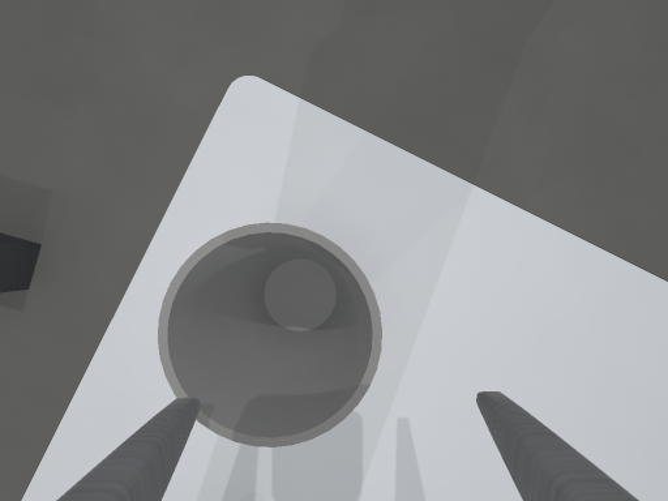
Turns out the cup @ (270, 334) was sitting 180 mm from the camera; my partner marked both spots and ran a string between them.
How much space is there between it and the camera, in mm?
180
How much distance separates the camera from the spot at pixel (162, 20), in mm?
203
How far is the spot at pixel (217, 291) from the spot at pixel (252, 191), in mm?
83
